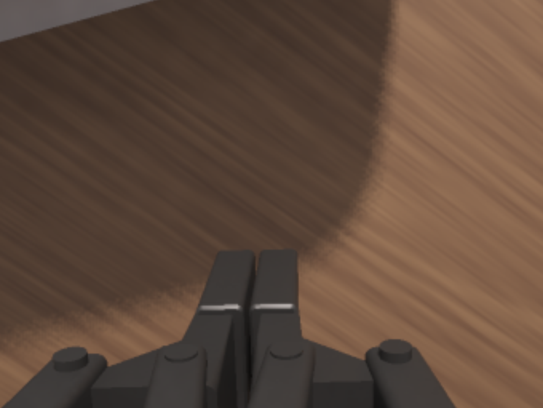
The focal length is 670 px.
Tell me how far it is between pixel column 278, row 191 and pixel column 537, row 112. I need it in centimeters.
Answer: about 7.4 cm
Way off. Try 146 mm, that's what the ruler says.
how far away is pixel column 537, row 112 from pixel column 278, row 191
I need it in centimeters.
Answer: 14.6 cm
